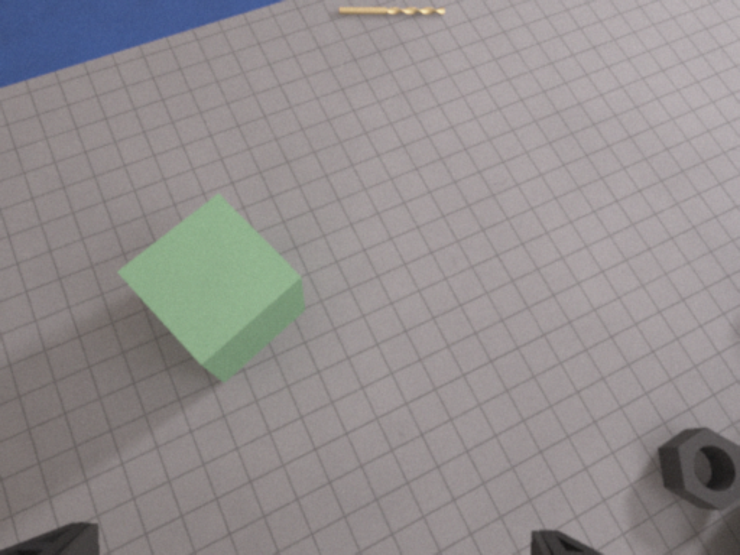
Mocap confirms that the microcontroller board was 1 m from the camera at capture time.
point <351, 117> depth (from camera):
0.25 m.
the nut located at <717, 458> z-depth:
0.21 m.
